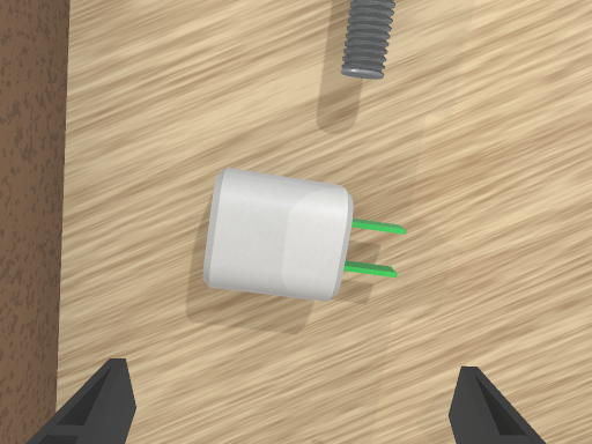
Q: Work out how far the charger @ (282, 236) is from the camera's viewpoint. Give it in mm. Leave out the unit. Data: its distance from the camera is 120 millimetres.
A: 120
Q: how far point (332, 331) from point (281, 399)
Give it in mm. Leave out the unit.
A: 28
